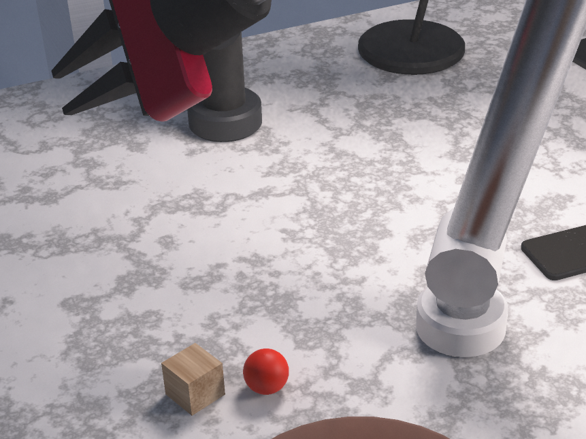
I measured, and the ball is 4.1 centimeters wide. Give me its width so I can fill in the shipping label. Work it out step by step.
Physical size = 4.1 cm (your figure)
So the width is 4.1 cm.
